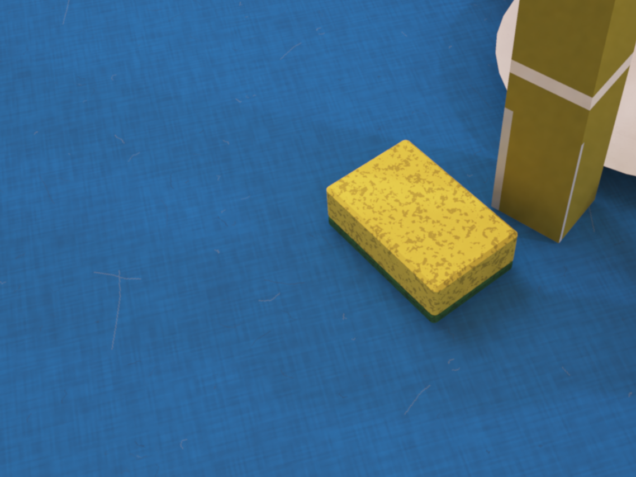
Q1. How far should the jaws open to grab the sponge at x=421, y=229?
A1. 63 millimeters.

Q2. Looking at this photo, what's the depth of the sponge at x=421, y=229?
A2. 499 millimeters.

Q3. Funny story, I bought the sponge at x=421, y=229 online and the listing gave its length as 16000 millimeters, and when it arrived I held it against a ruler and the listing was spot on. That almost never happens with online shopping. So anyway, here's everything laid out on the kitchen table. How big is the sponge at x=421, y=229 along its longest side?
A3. It looks closer to 92 millimeters, so I'd double-check that 16000 millimeters.

